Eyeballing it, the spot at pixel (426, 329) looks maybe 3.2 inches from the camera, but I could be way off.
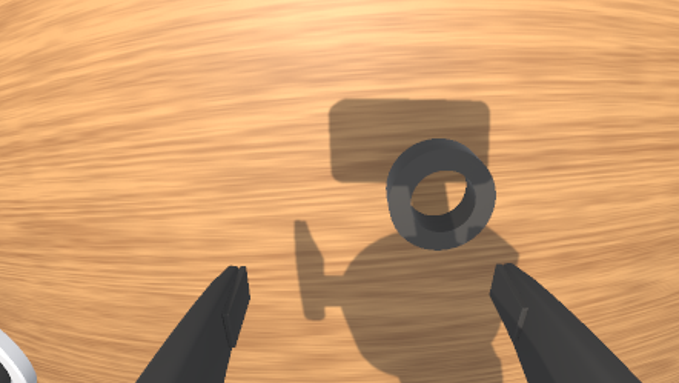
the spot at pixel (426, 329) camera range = 9.4 inches
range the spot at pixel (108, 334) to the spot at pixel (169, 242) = 4.5 inches
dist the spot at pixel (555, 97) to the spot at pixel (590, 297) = 5.6 inches
